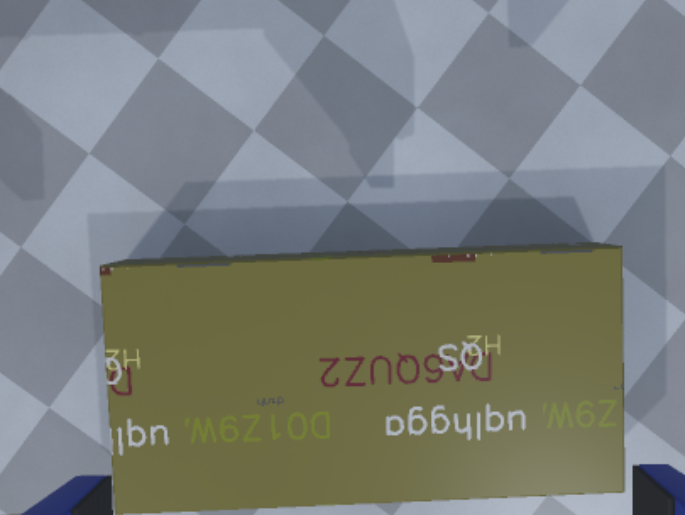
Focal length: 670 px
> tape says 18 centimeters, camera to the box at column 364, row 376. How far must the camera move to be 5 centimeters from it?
13 centimeters
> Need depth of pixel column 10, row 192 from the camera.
roughly 19.9 centimeters
